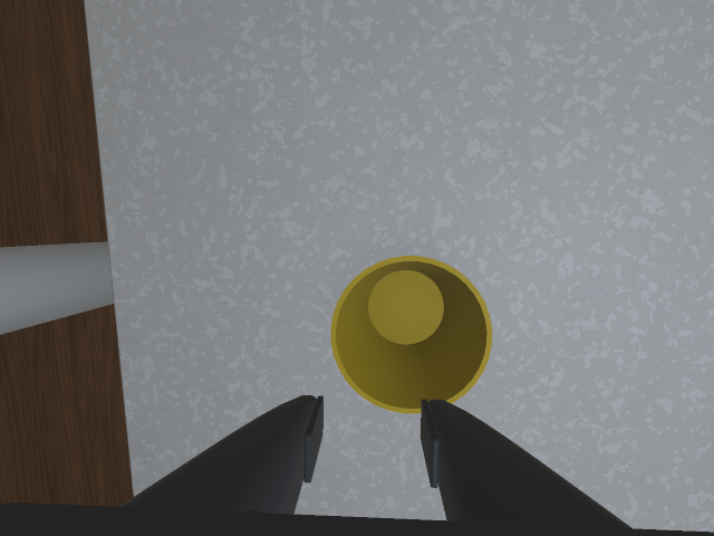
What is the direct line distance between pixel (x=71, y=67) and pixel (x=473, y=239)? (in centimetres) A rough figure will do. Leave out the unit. 114
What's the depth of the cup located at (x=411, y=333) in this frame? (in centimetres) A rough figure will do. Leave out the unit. 34
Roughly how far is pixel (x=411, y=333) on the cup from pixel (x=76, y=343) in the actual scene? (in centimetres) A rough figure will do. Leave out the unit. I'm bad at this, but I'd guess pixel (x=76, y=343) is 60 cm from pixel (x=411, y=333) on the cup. 109
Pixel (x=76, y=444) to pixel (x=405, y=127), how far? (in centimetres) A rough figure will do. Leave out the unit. 124
